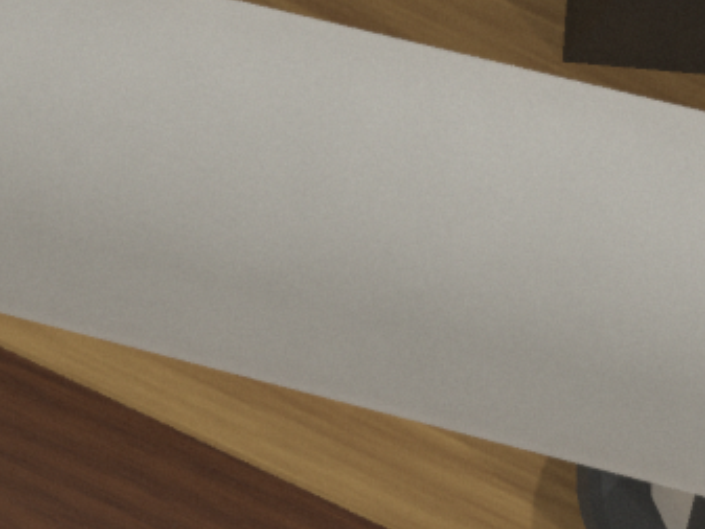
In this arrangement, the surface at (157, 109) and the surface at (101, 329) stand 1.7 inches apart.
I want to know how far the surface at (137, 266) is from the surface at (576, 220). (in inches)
~2.8 inches.
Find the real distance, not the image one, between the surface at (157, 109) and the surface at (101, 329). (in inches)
1.7 inches.
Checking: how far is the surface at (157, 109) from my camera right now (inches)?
~14.1 inches.
